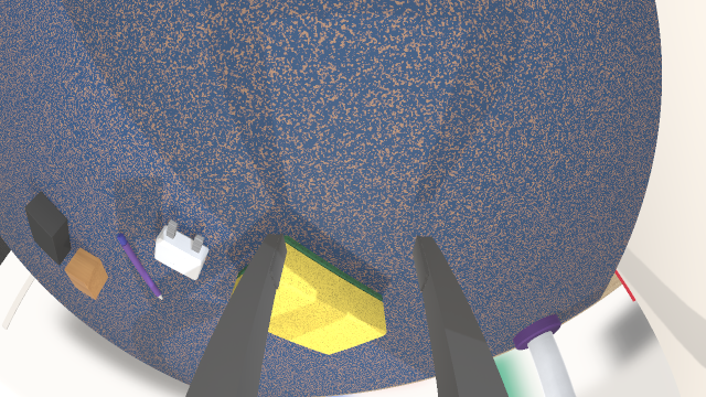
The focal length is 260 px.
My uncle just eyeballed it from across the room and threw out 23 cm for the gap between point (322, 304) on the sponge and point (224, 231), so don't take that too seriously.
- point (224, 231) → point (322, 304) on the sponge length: 8 cm
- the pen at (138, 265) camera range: 18 cm
